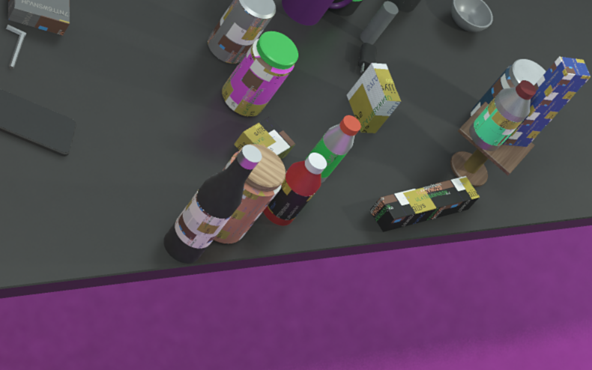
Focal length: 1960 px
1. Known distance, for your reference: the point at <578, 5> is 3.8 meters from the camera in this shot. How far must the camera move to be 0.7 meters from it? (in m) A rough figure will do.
3.1 meters
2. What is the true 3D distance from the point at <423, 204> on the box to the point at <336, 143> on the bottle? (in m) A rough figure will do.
about 0.2 meters
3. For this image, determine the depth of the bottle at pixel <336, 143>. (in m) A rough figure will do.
about 3.1 meters
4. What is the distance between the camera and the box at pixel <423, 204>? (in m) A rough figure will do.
about 3.2 meters
